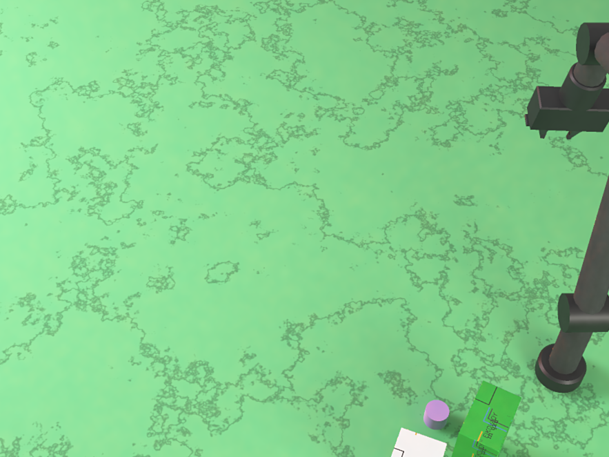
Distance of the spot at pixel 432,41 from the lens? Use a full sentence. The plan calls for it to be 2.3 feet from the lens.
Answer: The camera depth at the spot at pixel 432,41 is 6.7 feet.
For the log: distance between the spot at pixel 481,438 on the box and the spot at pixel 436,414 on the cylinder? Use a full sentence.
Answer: Measured in 3D, the distance from the spot at pixel 481,438 on the box to the spot at pixel 436,414 on the cylinder is 0.5 feet.
